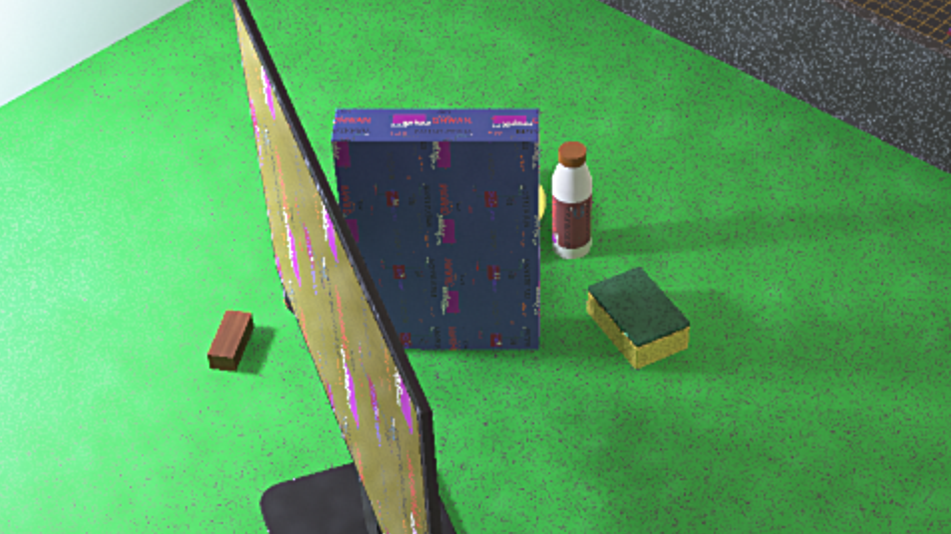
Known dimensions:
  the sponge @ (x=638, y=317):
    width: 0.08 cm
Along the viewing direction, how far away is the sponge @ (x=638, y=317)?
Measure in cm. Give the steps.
0.08 cm can't be right, so I'll go by the picture.
True span ~ 7.5 cm
Edges: (611, 340), (664, 295)
Span in the image = sqrt((664 - 611)**2 + (340 - 295)**2) = 70 px
Focal length ~ 1660 px
Depth = focal length * true span / span in the image = 1660 * 7.5 / 70 = 177.9 cm
